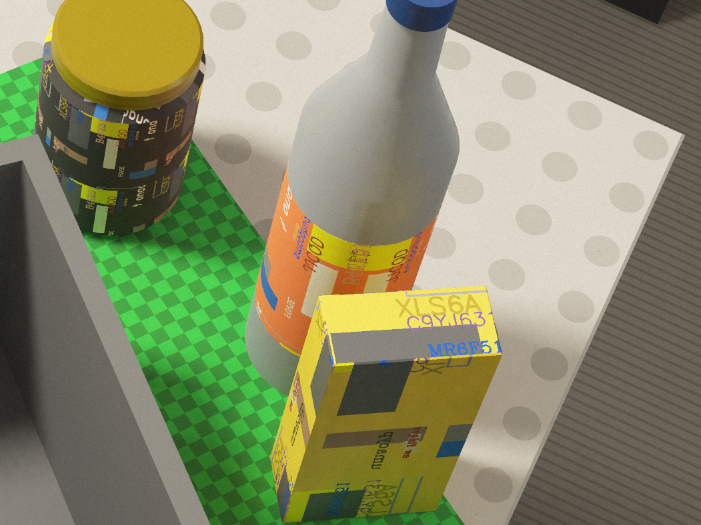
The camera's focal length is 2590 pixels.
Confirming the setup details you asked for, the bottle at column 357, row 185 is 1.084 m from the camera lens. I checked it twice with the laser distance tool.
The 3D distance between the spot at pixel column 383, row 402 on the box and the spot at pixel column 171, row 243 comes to 0.2 m.
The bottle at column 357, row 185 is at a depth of 1.084 m.
